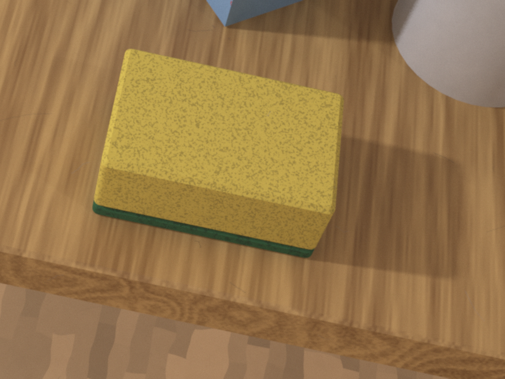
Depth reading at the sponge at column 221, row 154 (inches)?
17.6 inches.

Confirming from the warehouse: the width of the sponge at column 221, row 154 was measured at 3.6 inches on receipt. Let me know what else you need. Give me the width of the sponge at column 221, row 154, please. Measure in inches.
3.6 inches.

